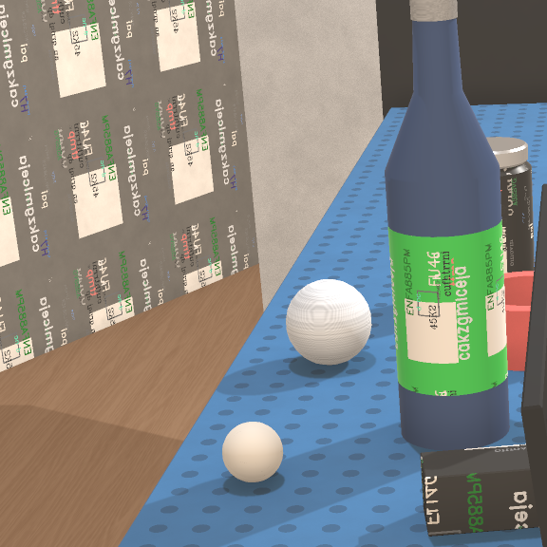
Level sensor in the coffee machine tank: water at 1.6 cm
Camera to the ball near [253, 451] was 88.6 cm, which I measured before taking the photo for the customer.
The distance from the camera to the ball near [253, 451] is 88.6 cm.
